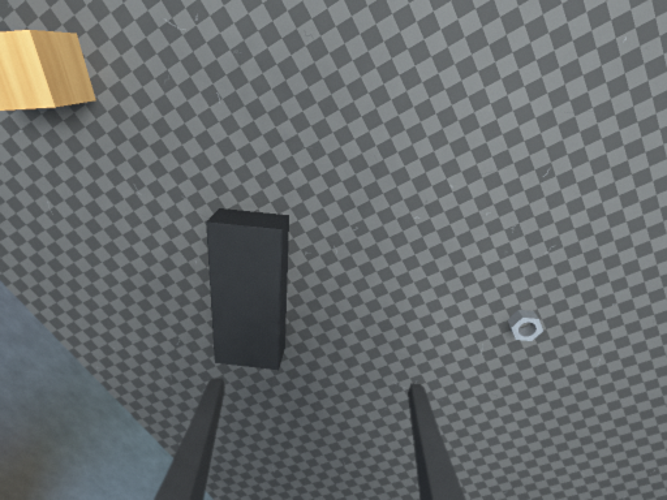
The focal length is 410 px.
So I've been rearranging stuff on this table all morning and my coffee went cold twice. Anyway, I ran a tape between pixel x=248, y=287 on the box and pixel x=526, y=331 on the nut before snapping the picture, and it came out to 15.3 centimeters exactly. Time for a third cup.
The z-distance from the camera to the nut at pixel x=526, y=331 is 22.7 centimeters.
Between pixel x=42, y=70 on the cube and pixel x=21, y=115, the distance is 5.2 centimeters.
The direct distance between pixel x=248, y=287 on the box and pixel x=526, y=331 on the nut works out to 15.3 centimeters.
